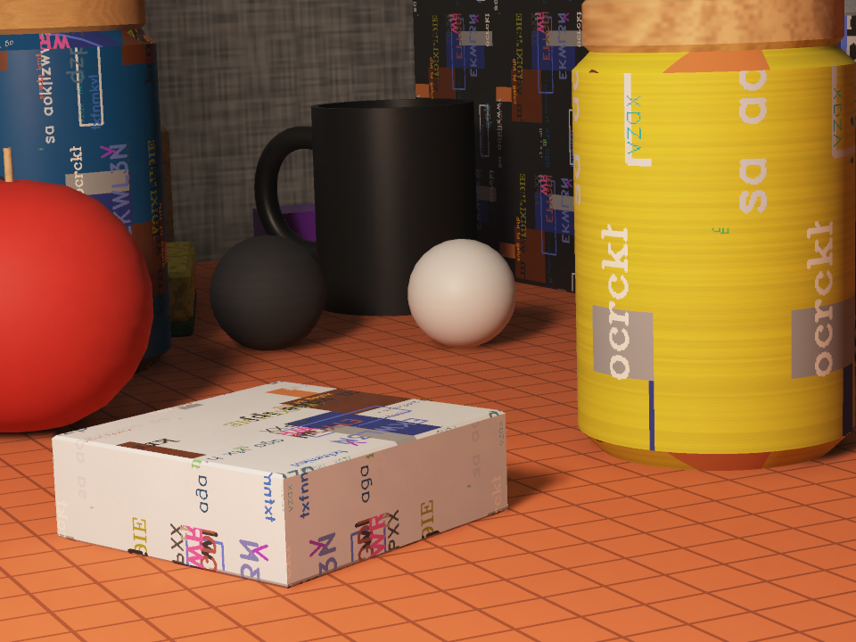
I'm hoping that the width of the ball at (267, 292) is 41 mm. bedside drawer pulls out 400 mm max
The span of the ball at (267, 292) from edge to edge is 42 mm.
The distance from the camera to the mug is 807 mm.
